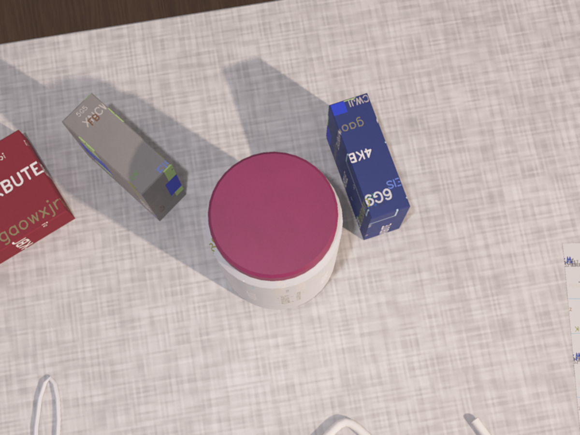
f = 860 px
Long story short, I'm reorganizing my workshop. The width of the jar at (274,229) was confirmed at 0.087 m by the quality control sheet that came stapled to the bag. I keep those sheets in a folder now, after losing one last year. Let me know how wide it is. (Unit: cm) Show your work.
Actual span = 8.7 cm (as stated)
No estimate is needed, so the answer is 8.7 cm.
